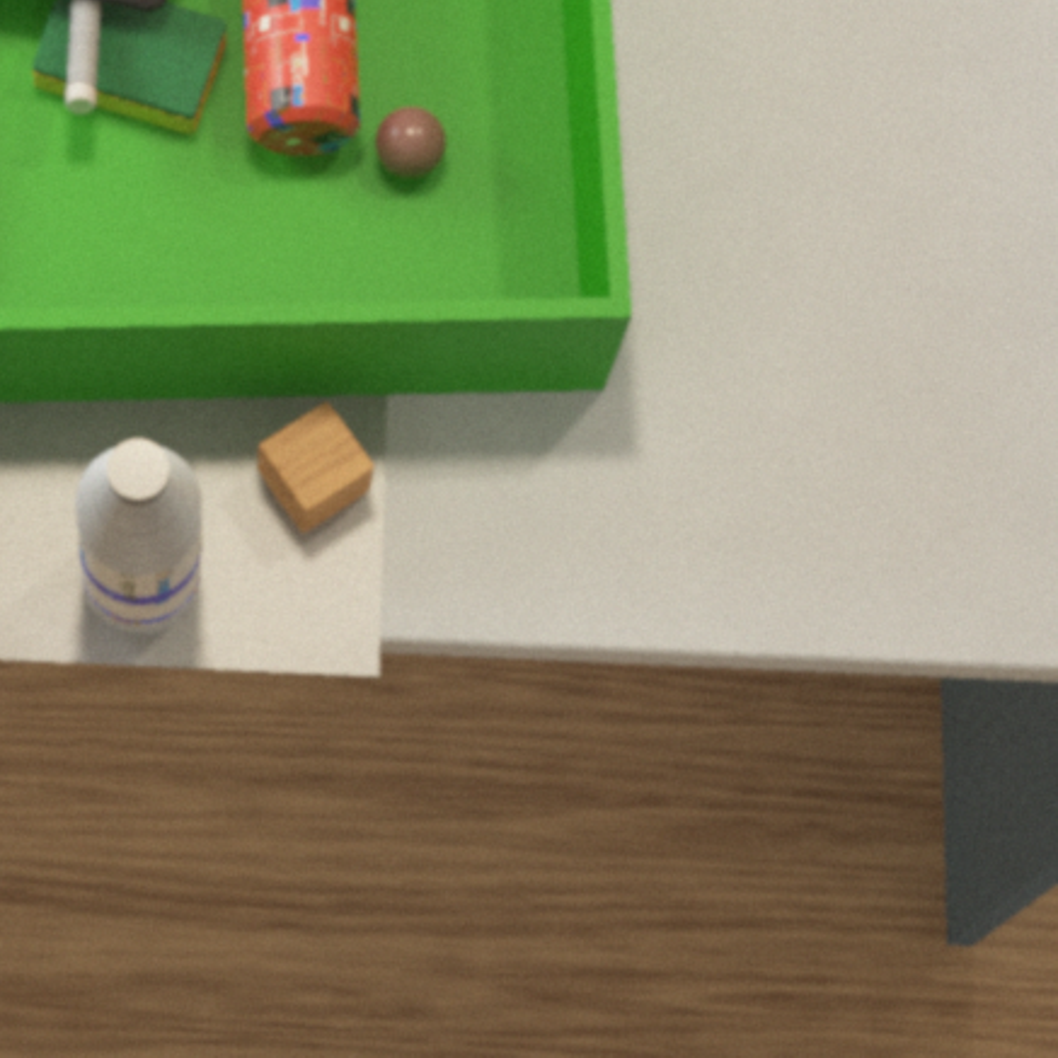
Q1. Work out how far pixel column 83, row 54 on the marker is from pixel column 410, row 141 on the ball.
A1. approx. 19 cm

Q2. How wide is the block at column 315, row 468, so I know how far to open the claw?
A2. approx. 5 cm

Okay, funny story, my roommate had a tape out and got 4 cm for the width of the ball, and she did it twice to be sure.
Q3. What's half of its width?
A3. 2 cm

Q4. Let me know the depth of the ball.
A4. approx. 194 cm

